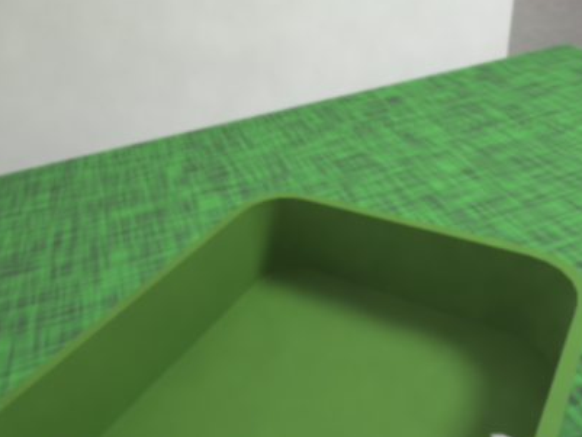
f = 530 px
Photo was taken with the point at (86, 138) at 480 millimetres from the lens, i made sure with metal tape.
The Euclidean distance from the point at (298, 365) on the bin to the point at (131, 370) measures 62 millimetres.
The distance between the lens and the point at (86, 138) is 480 millimetres.
